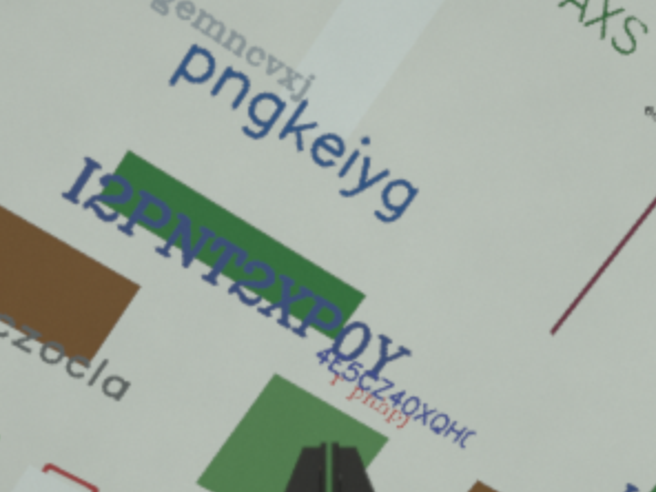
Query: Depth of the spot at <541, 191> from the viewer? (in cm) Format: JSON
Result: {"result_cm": 26}
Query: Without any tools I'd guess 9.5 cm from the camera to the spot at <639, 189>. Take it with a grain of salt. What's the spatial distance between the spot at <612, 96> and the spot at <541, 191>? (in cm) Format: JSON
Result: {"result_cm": 3.7}
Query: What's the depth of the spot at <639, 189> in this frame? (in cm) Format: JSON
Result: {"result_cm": 26.2}
